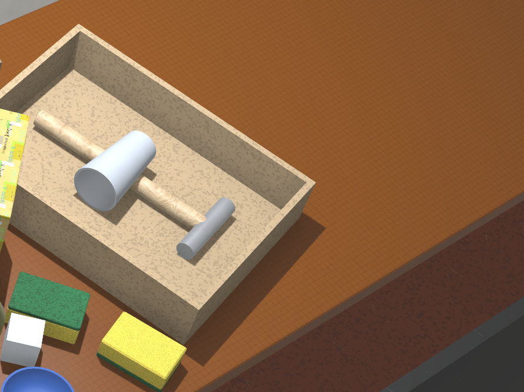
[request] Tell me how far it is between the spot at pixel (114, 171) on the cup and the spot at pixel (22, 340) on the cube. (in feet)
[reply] approx 1 foot
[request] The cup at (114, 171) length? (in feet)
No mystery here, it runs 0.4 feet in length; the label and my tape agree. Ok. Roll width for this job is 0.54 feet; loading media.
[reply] 0.4 feet end to end.
